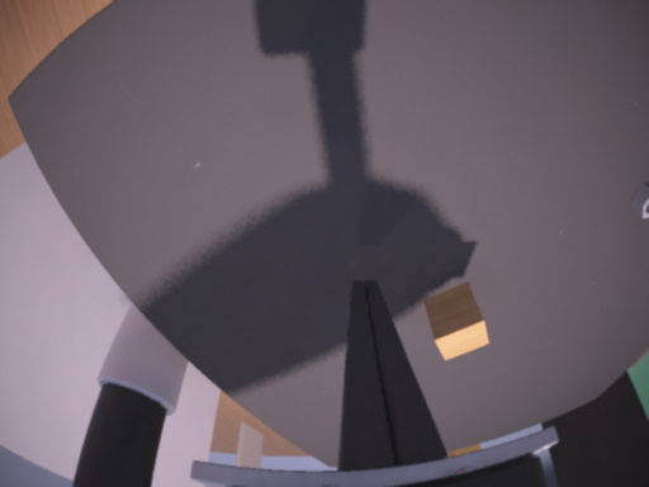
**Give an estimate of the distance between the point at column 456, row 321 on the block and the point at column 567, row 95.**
11.9 centimetres

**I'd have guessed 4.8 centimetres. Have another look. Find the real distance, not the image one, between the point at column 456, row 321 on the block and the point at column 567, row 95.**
11.9 centimetres

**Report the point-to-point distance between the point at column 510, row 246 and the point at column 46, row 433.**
57 centimetres

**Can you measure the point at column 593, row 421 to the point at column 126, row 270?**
229.1 centimetres

